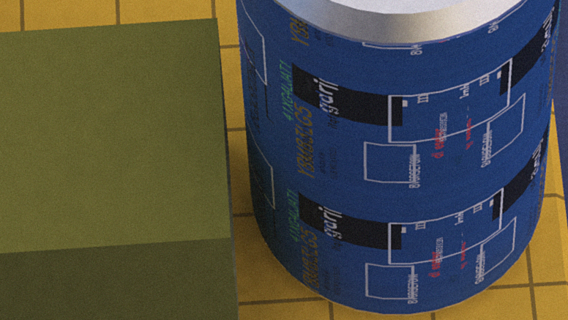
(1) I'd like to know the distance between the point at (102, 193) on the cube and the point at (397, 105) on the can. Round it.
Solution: That's roughly 3 inches.
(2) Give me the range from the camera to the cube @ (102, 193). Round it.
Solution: 26 inches or so.
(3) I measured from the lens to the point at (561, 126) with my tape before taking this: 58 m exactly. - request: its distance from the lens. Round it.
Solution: It looks closer to 58 inches, so I'd double-check that 58 m.
